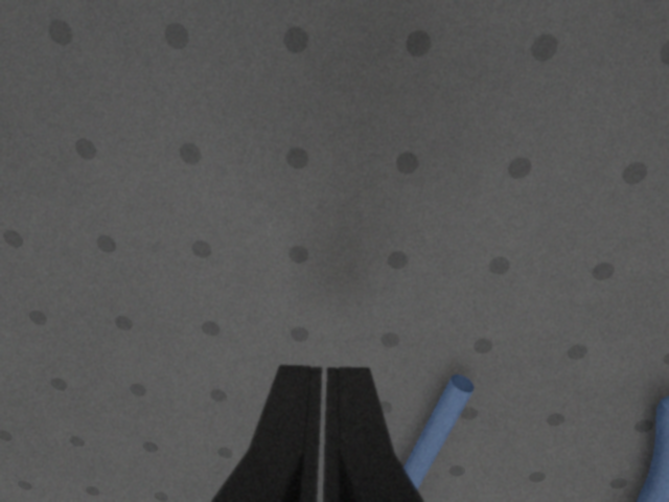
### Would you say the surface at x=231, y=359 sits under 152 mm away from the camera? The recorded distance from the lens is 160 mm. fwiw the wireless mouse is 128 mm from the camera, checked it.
No.

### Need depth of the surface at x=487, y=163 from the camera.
The camera is 124 mm from the surface at x=487, y=163.

